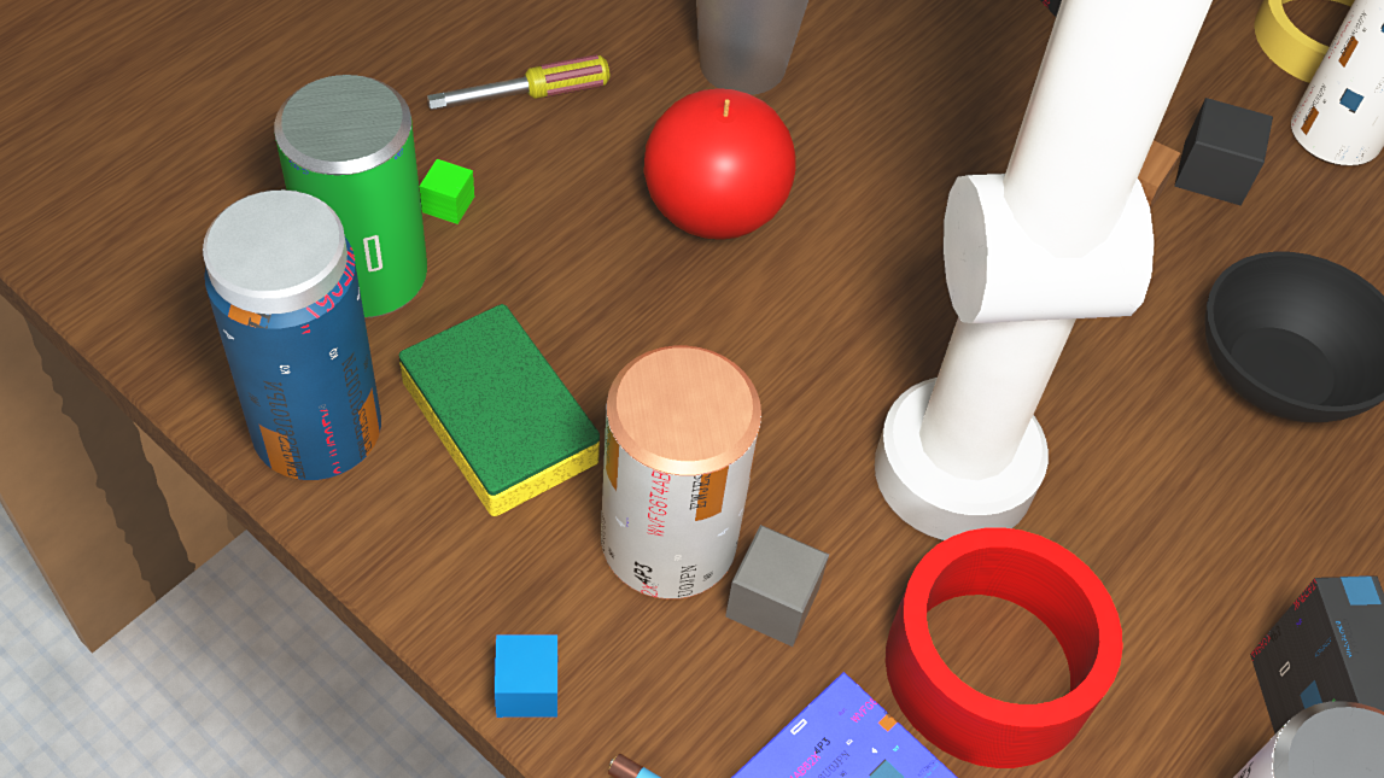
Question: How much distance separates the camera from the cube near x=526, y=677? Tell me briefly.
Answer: Looks like 687 mm.

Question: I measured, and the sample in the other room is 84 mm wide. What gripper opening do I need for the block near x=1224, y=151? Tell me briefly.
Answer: Around 44 mm across.

